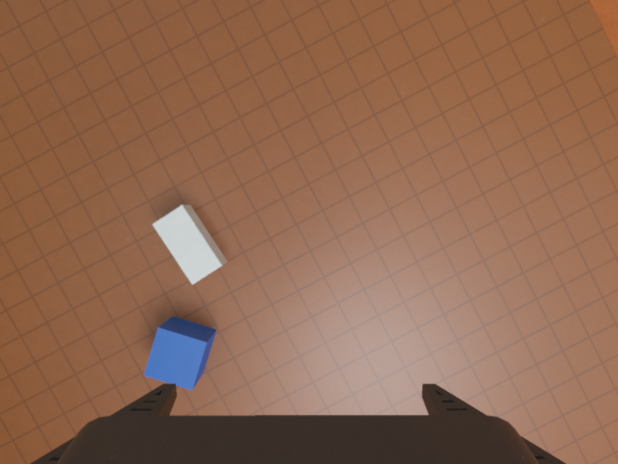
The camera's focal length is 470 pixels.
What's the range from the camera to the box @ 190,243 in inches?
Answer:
Approx. 17.3 inches
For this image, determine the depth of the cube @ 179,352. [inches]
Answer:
Approx. 16.9 inches
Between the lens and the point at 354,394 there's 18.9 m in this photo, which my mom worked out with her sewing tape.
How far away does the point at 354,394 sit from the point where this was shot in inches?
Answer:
That 18.9 m doesn't fit this picture. I'd estimate 18.9 inches.
